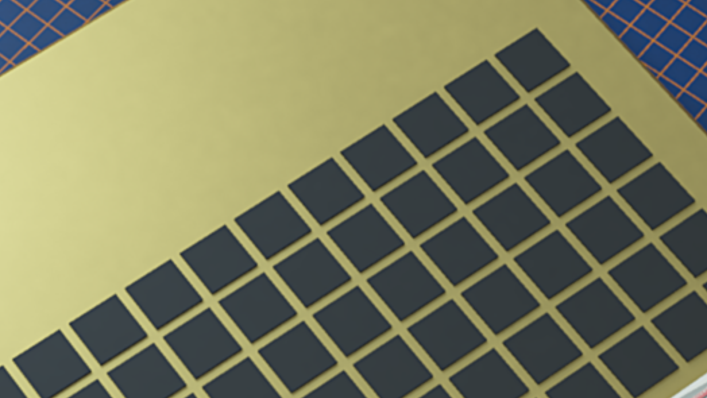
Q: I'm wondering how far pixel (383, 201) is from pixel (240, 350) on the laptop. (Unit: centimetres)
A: approx. 6.2 centimetres
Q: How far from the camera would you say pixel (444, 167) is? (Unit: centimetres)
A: approx. 73.3 centimetres
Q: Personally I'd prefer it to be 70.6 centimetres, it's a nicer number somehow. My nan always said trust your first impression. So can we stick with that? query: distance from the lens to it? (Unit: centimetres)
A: approx. 73.3 centimetres
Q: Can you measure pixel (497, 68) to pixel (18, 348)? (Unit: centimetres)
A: approx. 16.6 centimetres
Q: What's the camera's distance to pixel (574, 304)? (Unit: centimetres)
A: approx. 71.2 centimetres
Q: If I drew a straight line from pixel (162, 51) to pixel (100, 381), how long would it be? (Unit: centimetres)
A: approx. 10.9 centimetres
